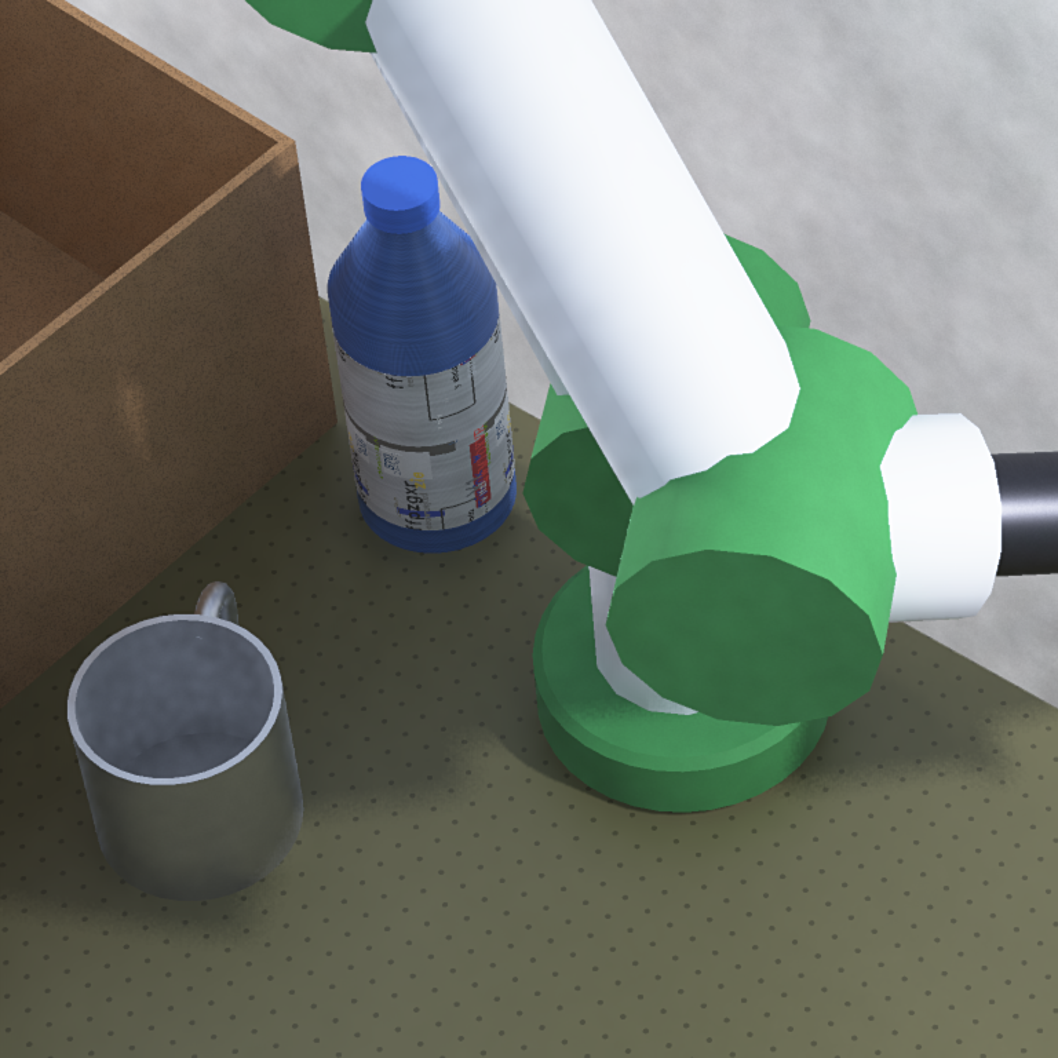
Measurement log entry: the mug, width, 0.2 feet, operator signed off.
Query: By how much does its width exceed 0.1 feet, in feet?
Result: 0.1 feet
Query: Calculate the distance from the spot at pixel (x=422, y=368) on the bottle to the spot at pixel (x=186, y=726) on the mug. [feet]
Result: approximately 0.4 feet
